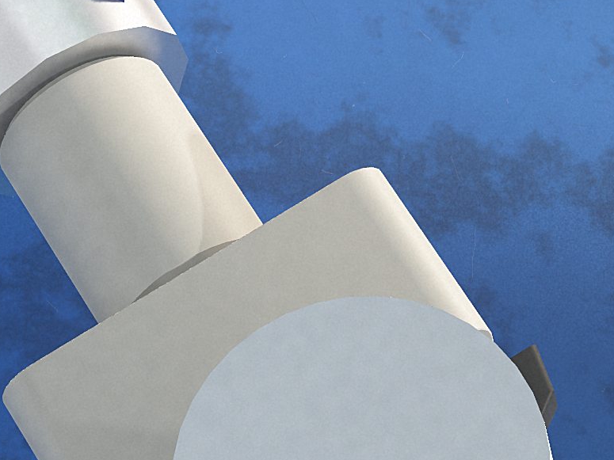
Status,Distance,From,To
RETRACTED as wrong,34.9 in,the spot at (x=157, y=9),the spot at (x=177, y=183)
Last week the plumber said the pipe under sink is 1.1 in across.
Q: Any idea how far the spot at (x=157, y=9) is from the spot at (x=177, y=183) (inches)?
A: 2.6 in
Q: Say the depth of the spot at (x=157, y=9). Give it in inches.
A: 39.8 in
